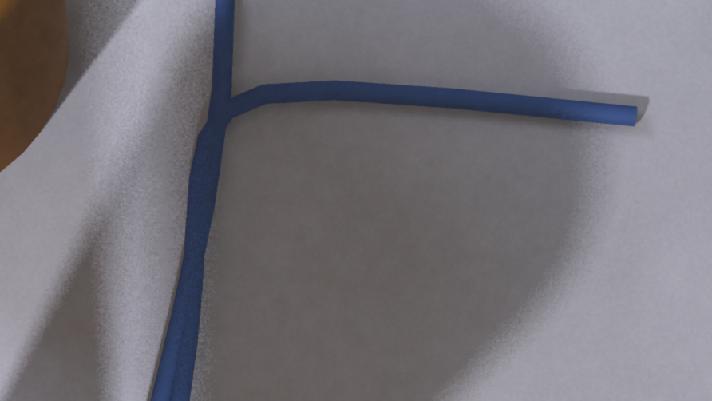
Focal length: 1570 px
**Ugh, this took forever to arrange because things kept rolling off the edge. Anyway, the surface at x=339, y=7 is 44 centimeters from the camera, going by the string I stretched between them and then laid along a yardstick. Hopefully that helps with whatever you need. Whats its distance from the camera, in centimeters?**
44 centimeters

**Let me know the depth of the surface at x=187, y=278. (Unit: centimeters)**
41.6 centimeters

